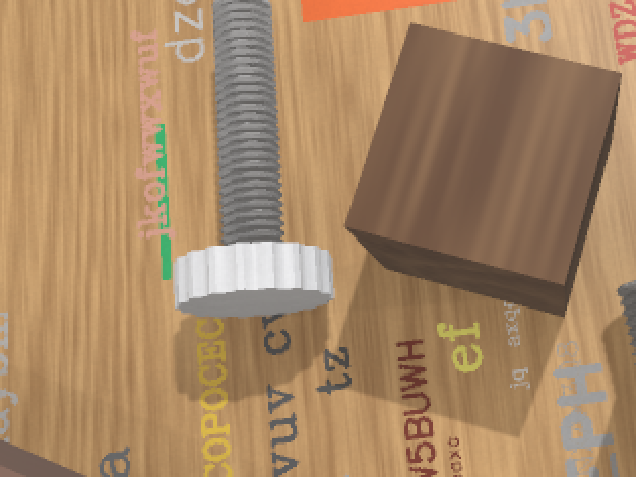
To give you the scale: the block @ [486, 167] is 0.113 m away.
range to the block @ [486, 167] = 0.113 m
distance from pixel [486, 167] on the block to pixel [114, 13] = 0.076 m
